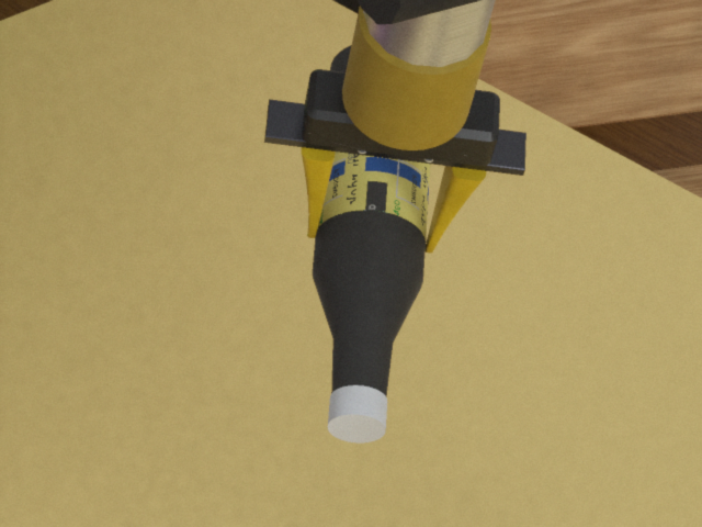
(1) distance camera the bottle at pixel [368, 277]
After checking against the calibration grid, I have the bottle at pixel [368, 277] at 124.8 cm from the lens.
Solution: 124.8 cm
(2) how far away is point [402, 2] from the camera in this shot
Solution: 103.4 cm
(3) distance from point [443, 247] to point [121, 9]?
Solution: 45.9 cm
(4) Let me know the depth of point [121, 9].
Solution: 197.4 cm
